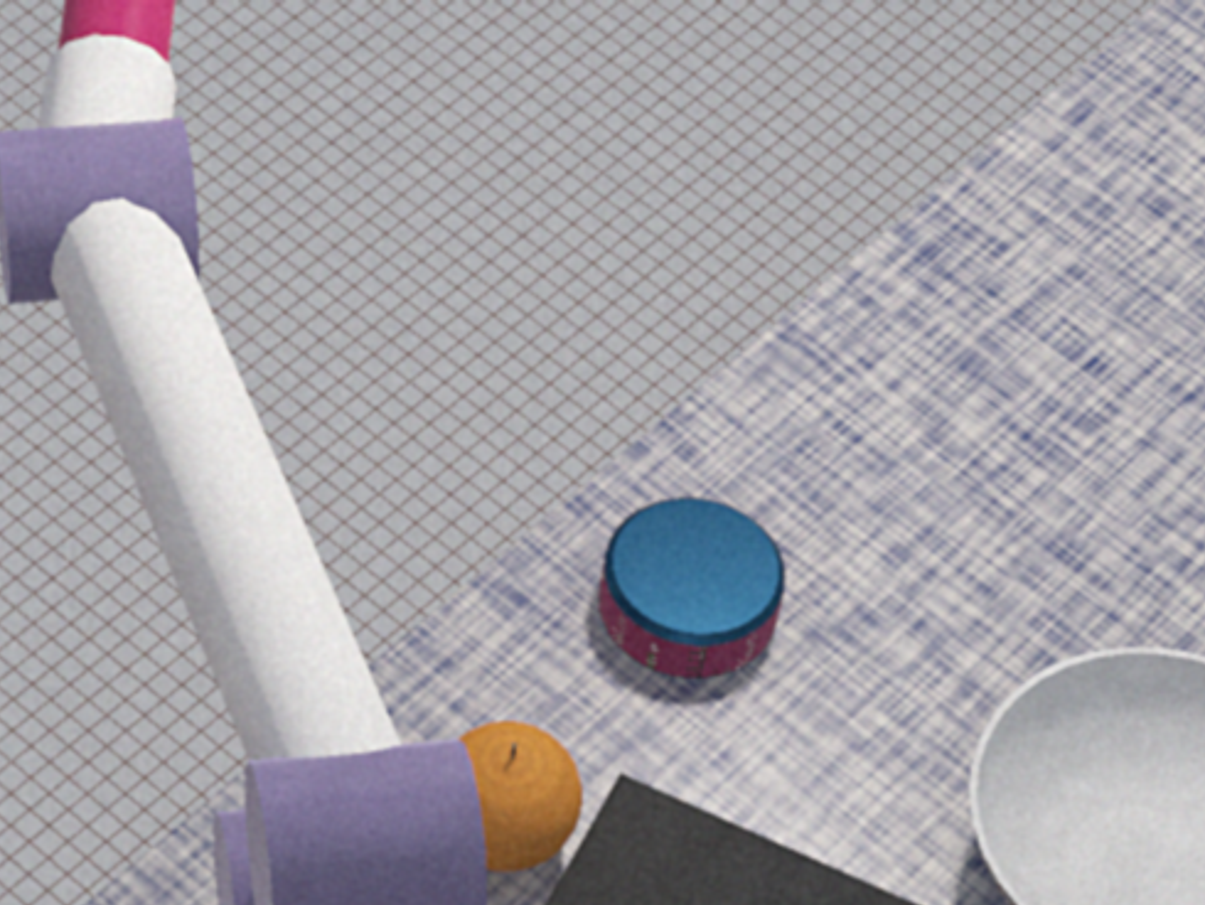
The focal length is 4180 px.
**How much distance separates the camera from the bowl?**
Somewhere near 6.3 feet.

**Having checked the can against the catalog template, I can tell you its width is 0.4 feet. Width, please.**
You said it's 0.4 feet.

